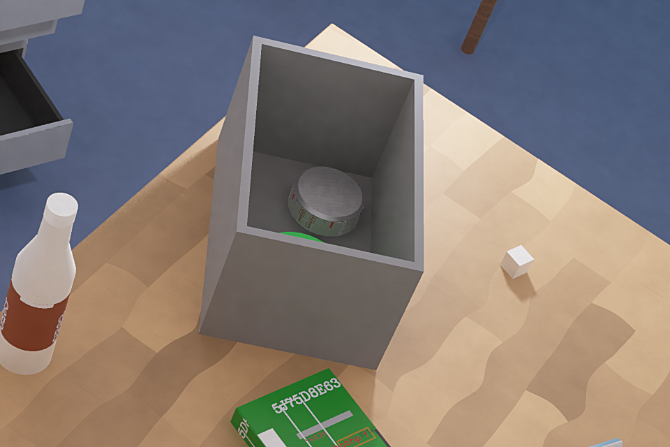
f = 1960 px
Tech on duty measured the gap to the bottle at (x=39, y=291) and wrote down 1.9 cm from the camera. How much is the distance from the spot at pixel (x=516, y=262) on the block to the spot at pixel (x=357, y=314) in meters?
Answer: My estimate is 0.28m.
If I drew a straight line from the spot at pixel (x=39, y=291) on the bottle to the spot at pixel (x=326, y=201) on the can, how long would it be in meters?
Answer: Looks like 0.44m.
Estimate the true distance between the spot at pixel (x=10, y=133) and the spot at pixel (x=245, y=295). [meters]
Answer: Around 1.36m.
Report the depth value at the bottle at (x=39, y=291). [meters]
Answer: I think there's been a mix-up: it looks like 1.91m, not 1.9 cm.
